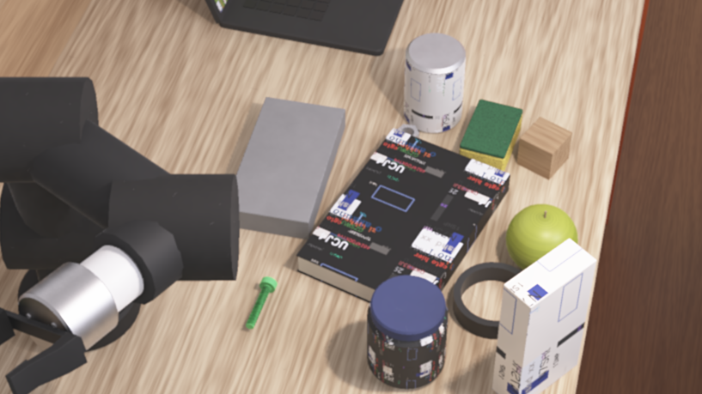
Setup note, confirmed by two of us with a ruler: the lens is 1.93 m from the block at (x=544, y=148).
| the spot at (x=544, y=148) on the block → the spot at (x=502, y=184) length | 0.08 m. |
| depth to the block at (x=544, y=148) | 1.93 m. |
